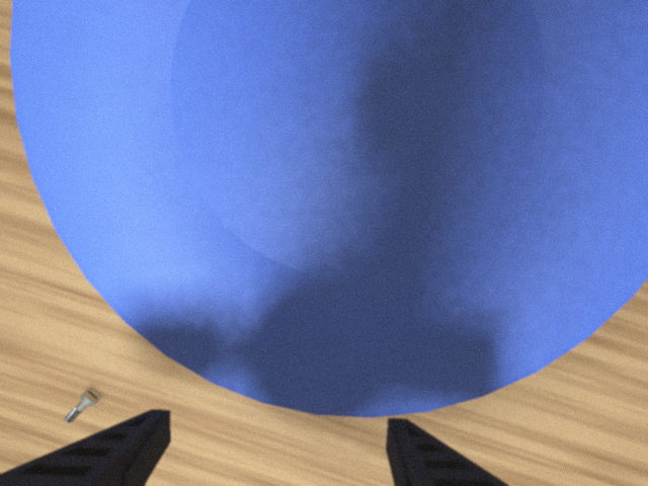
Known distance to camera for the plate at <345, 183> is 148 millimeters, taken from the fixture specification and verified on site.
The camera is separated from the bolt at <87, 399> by 167 millimeters.
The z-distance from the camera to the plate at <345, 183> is 148 millimeters.
